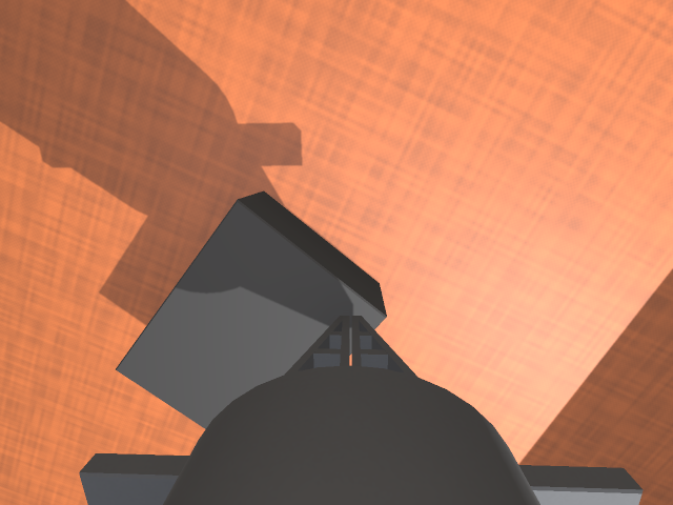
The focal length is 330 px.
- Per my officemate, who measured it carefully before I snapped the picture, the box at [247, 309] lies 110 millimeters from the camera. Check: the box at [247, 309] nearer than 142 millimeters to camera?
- Yes
